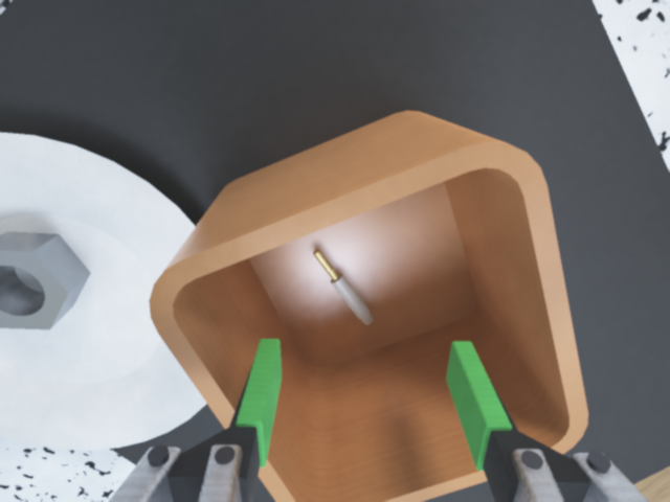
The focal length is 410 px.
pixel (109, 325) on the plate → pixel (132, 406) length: 0.048 metres
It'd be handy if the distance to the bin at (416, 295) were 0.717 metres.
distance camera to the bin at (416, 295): 0.213 metres
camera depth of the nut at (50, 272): 0.173 metres
